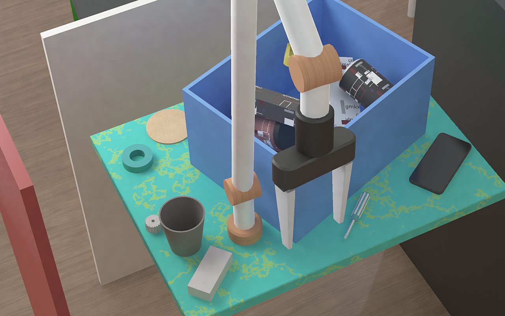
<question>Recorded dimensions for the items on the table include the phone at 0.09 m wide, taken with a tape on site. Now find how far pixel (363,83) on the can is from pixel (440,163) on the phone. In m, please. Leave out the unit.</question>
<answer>0.29</answer>
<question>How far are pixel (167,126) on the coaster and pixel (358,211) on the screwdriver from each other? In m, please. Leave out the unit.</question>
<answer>0.56</answer>
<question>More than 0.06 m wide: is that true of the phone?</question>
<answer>yes</answer>
